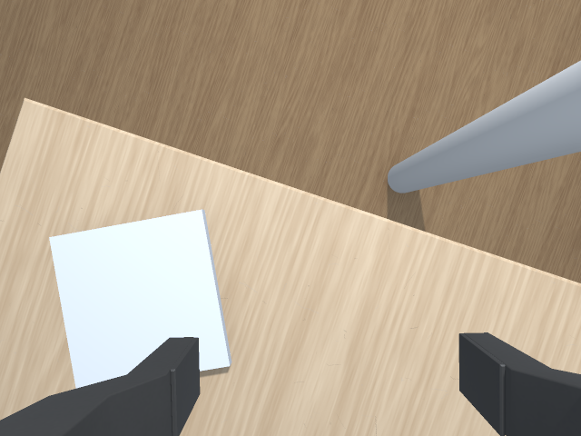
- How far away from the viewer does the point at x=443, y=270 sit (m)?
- Approximately 0.237 m
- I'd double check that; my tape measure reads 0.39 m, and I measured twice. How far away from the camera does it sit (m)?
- 0.39 m
